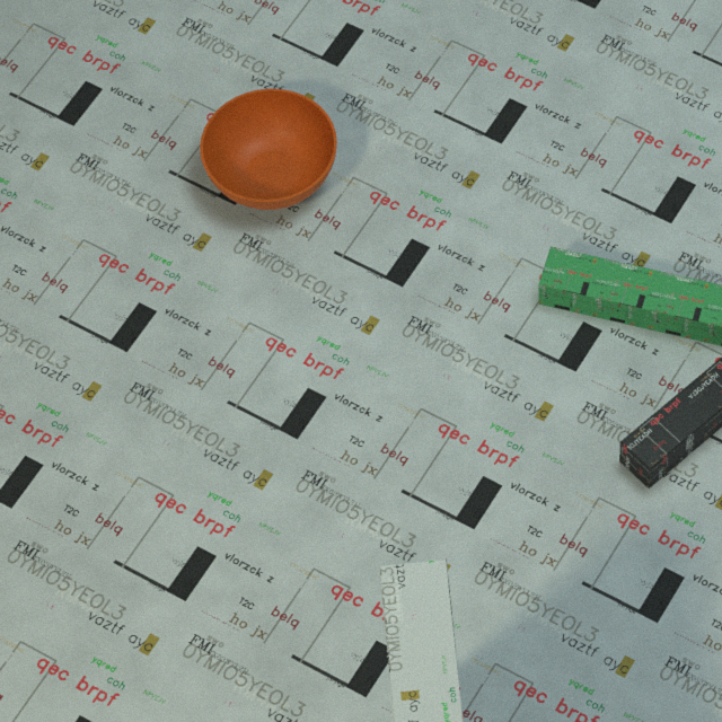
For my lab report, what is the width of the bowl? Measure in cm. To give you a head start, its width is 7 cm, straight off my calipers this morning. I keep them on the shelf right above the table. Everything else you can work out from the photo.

7 cm

